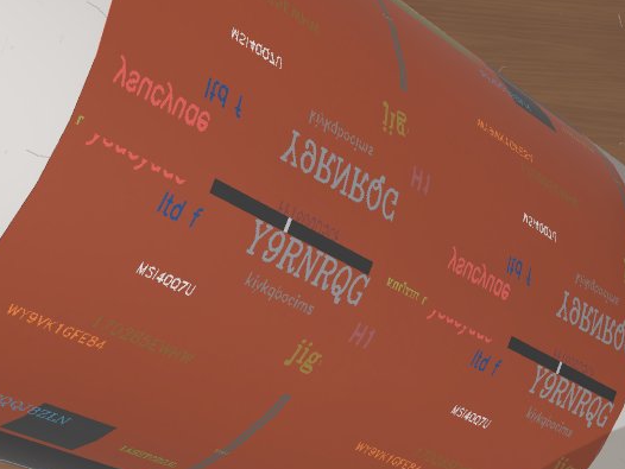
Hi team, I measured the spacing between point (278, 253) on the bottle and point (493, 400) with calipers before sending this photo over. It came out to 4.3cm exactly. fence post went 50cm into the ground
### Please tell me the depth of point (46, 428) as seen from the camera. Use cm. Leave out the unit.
17.2

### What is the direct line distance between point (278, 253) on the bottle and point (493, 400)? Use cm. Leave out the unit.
4.3

